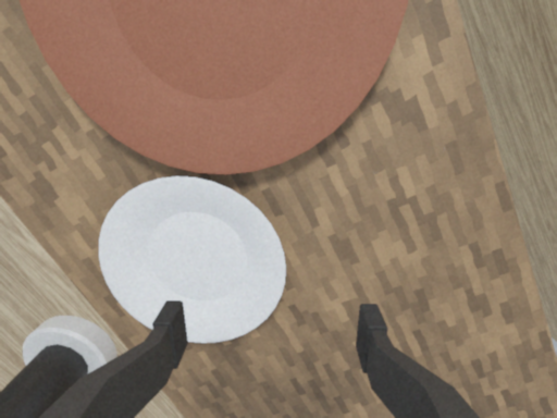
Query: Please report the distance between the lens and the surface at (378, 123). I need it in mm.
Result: 235 mm
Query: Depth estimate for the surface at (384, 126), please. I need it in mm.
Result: 236 mm
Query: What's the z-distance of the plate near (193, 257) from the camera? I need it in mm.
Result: 282 mm
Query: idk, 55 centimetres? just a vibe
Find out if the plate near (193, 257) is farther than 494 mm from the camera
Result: no
